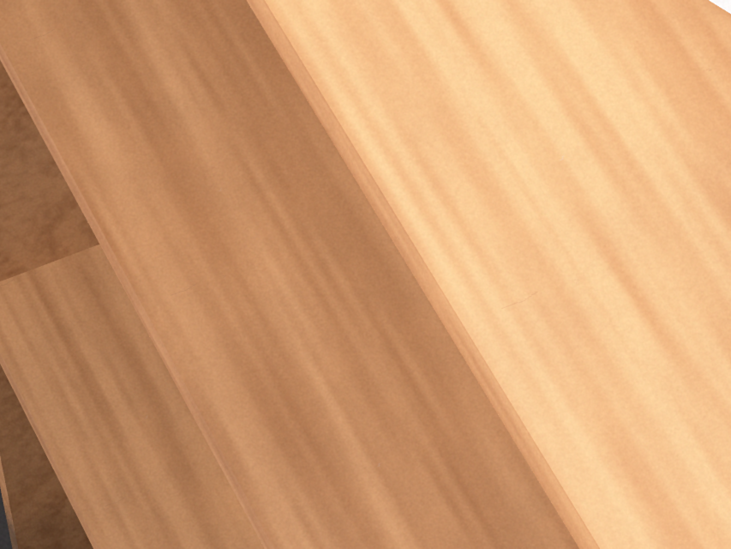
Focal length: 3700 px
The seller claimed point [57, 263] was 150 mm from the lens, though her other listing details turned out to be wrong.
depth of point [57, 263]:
960 mm
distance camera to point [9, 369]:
939 mm
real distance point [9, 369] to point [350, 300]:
226 mm
